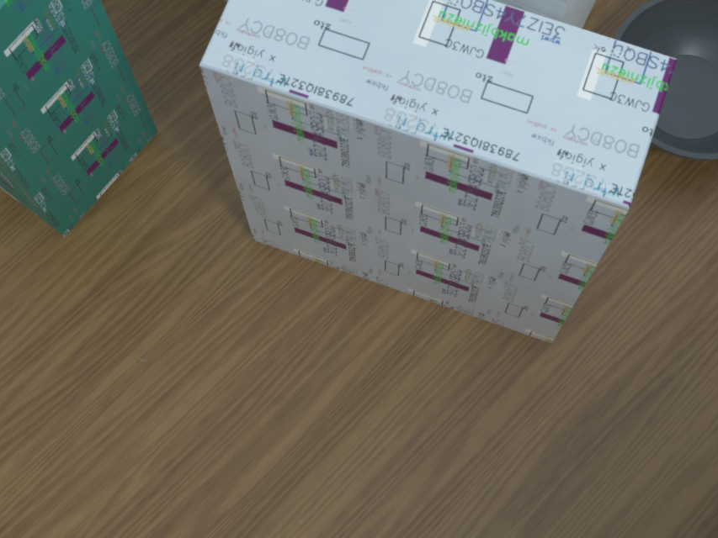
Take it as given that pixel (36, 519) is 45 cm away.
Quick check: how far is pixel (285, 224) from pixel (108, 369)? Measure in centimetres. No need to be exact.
9 cm

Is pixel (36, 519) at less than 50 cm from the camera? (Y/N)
Y

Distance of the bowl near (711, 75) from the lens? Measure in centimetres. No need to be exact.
50 cm

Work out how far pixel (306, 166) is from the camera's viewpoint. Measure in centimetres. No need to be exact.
38 cm

